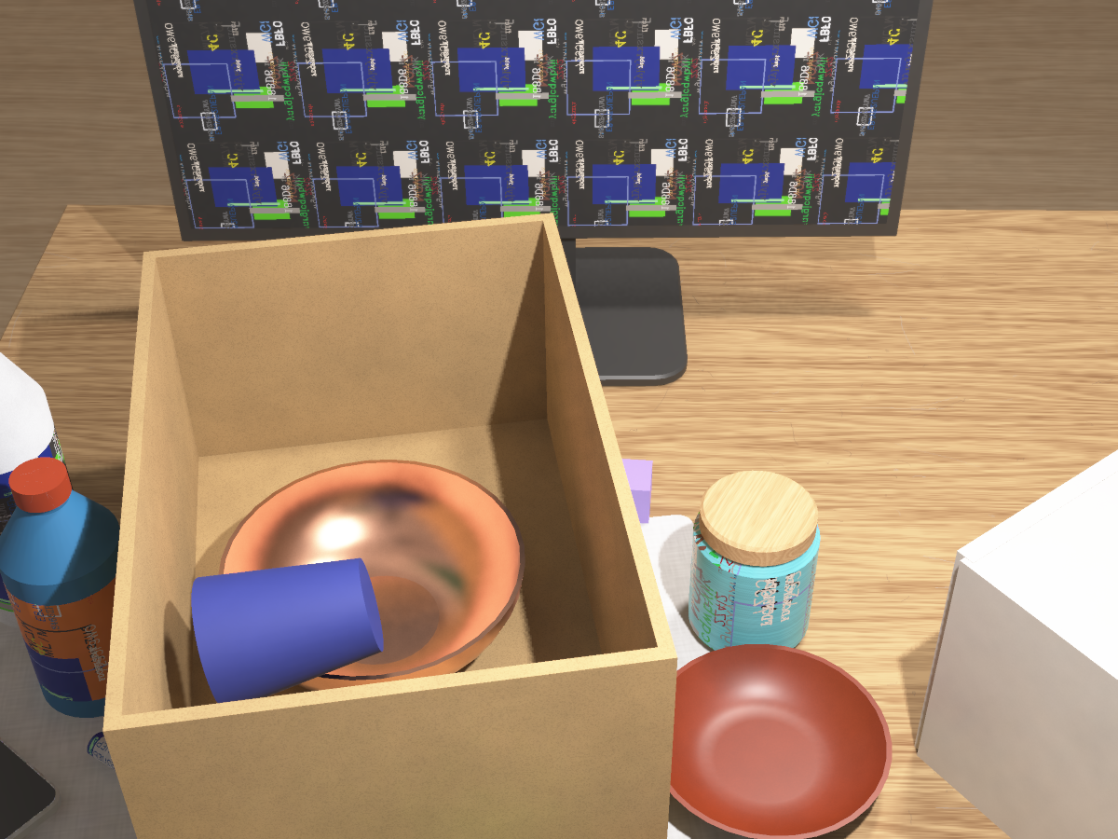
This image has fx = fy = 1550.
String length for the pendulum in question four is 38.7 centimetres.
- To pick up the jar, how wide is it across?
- 7.2 centimetres
